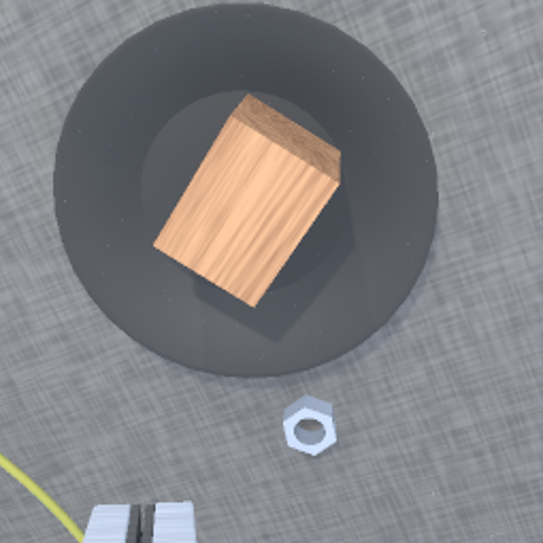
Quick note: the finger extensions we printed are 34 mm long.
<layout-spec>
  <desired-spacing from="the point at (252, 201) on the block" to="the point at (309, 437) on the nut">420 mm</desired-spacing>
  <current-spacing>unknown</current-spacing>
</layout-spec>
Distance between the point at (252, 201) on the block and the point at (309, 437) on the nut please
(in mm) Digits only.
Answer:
161
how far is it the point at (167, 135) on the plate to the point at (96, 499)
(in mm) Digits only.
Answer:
227
